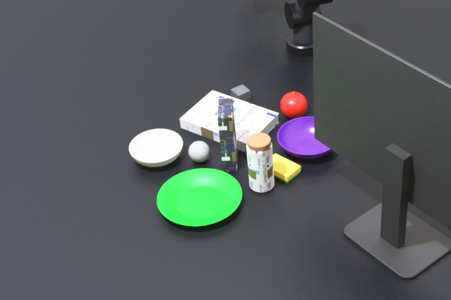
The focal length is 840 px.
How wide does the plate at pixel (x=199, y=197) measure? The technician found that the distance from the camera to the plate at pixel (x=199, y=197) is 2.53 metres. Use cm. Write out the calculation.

Depth = 253.0 cm (from the question)
Opposite edges: (157, 197), (241, 197)
Span in pixels = 241 - 157 = 84 px
Real span = depth × span in pixels / focal length = 253.0 × 84 / 840 = 25.3 cm
